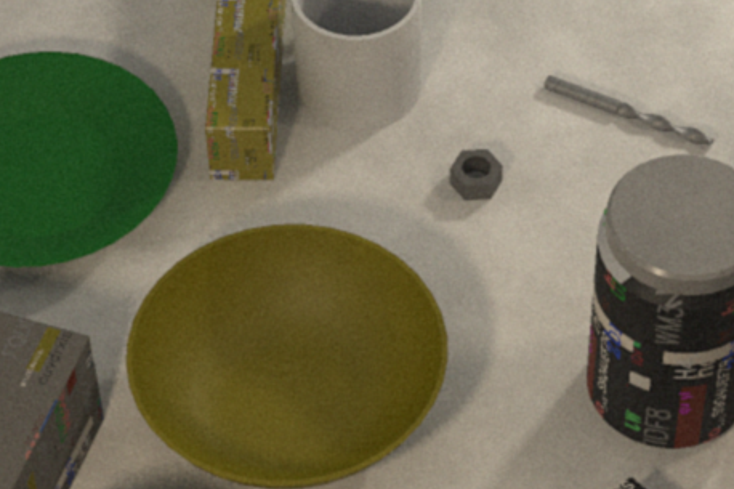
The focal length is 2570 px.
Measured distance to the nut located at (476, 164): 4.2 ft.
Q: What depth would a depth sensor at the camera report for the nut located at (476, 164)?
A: From what you told me, 4.2 ft.
